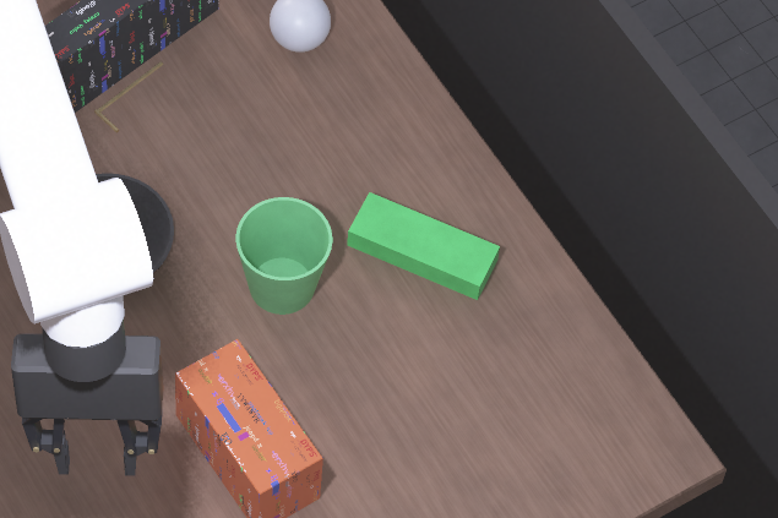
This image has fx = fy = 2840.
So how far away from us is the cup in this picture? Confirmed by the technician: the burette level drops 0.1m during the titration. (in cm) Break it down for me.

Physical size ≈ 7.6 cm
Edge pixels: (240, 255), (327, 255)
Size in the image = 327 − 240 = 87 px
Depth = focal length × physical size ÷ size in the image = 2840 × 7.6 ÷ 87 = 248.1 cm
